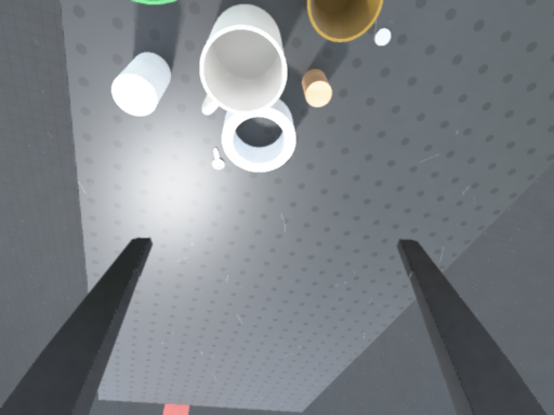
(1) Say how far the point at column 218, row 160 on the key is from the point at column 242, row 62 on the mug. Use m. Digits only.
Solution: 0.162
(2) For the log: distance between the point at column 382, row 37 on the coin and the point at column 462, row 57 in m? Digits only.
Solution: 0.121
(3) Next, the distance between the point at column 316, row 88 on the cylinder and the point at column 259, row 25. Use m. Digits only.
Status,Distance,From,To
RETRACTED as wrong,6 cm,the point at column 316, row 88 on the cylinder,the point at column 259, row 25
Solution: 0.119
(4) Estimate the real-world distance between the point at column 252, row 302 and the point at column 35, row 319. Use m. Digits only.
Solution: 1.928
